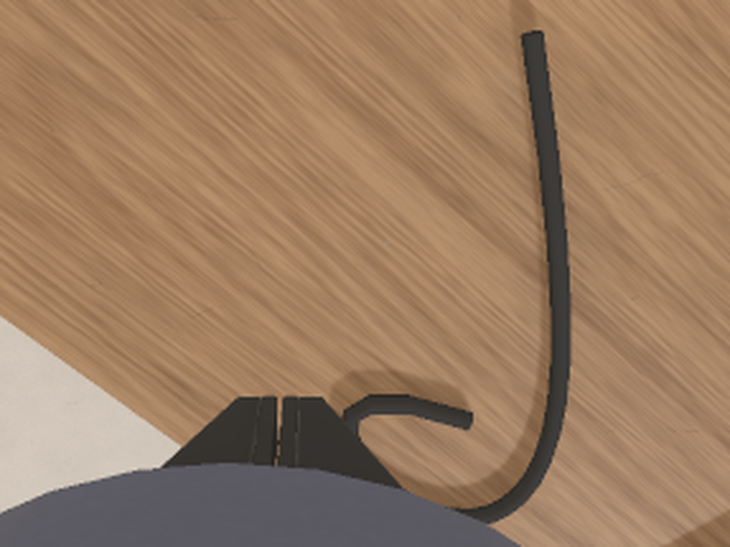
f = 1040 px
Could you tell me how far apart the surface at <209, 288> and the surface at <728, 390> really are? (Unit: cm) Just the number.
17.9

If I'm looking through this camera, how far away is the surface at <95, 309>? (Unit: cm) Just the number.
32.9

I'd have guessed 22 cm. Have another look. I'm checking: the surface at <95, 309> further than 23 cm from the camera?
yes

